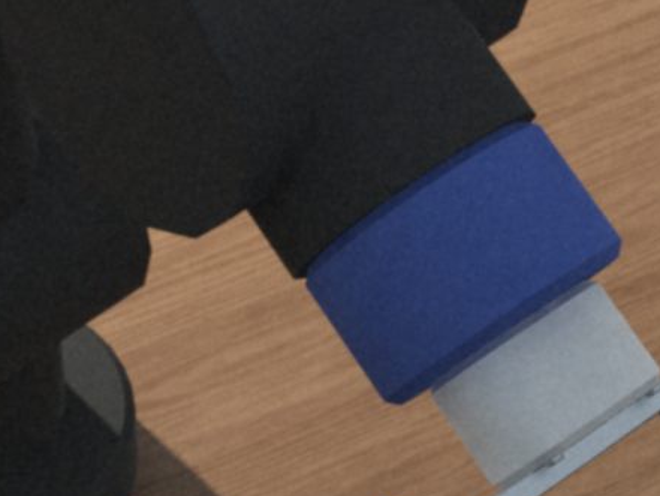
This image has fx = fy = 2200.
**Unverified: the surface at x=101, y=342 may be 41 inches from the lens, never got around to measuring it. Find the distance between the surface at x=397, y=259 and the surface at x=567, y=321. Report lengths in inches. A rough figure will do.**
About 2 inches.

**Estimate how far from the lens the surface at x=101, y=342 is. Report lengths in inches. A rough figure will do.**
About 33 inches.

